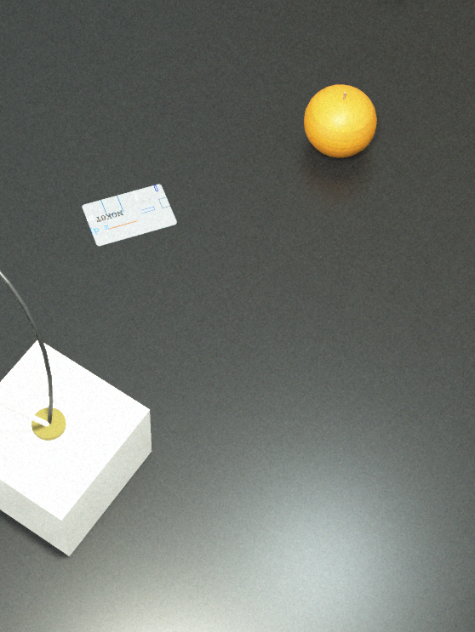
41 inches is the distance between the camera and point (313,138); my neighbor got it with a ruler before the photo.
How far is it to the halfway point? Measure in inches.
20.5 inches
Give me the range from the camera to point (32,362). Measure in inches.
34.5 inches
